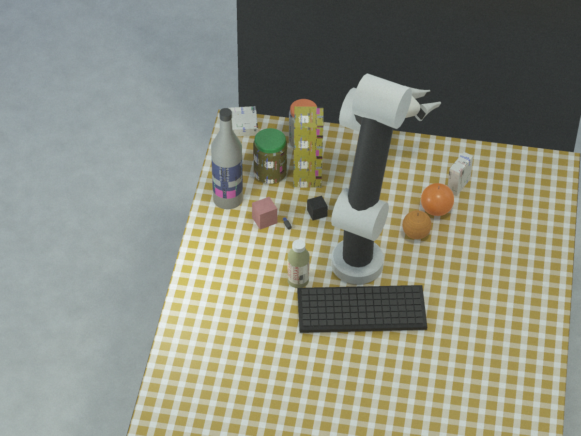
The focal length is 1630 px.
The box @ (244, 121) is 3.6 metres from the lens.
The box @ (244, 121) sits 3.6 metres from the camera.
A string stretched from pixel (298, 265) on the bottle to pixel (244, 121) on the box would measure 0.48 metres.
